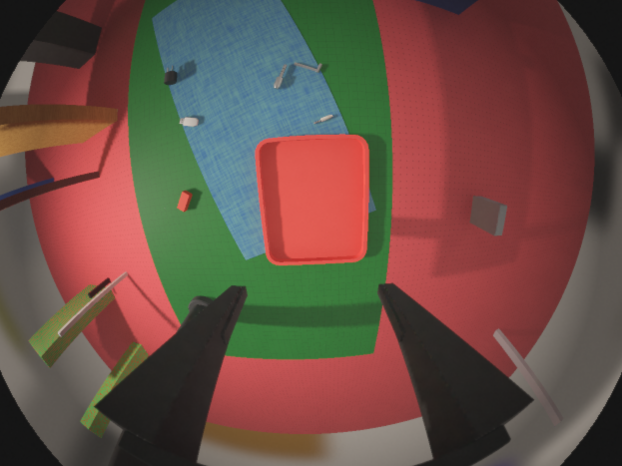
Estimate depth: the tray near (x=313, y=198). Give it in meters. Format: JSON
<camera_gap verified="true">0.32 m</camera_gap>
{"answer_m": 0.32}
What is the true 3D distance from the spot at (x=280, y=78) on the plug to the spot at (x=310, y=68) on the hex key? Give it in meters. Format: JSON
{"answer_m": 0.048}
